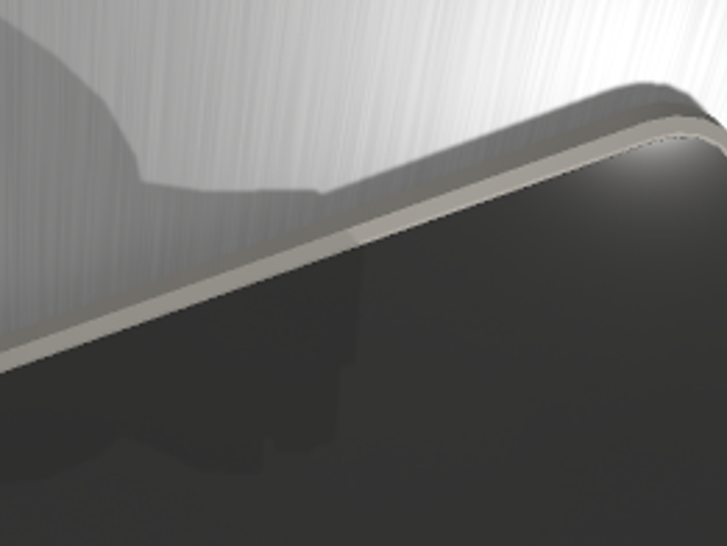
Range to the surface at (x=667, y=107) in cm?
14.7
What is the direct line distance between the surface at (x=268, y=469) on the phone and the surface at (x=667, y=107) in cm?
6.9
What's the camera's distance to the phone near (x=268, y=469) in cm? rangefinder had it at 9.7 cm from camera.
9.7
